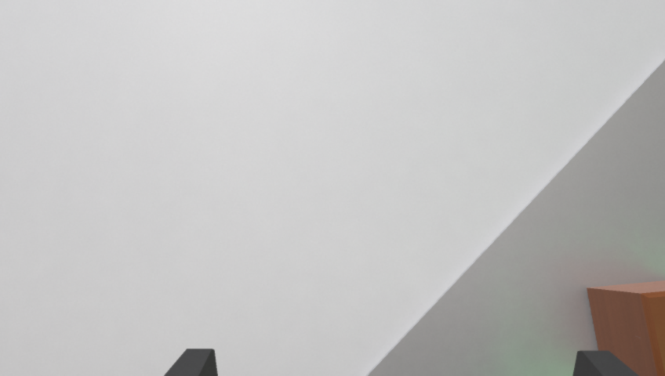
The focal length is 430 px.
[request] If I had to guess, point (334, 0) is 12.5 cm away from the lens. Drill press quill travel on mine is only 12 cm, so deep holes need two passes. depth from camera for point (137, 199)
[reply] 14.1 cm.
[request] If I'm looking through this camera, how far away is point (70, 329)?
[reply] 13.4 cm.
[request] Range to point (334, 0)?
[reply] 15.1 cm.
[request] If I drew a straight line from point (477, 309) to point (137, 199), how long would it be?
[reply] 11.3 cm.
